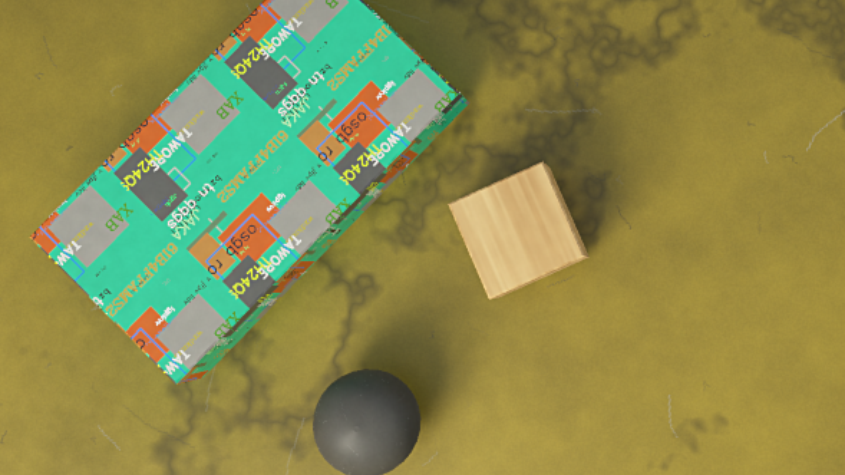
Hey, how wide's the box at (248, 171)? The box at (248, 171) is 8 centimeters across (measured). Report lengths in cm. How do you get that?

Actual size ~ 8.0 cm (from the question)
No estimate is needed, so the answer is 8.0 cm.
